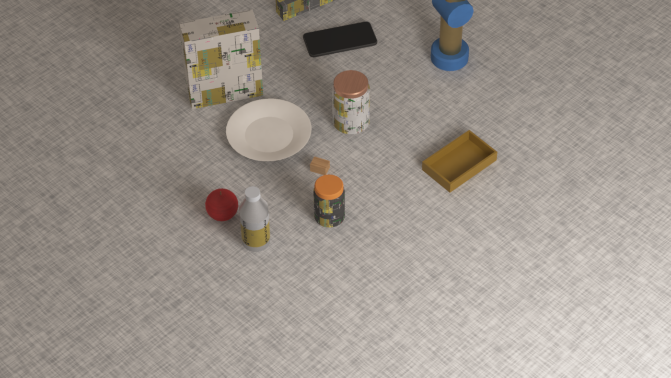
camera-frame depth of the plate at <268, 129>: 3.44 meters
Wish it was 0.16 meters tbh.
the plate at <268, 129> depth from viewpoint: 3.44 meters
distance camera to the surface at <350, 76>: 3.38 meters
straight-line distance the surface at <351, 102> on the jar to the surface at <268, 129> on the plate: 0.2 meters
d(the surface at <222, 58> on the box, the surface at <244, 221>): 0.42 meters
